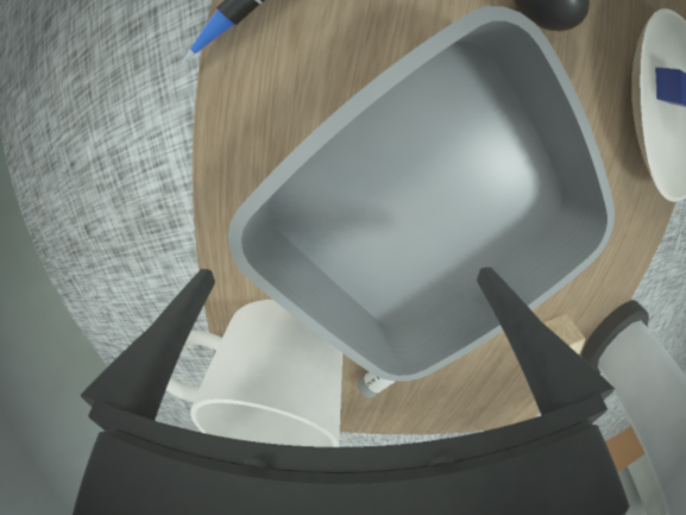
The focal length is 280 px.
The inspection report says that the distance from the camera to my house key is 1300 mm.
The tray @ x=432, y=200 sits 137 mm from the camera.
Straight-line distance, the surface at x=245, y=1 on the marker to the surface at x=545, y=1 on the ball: 129 mm.
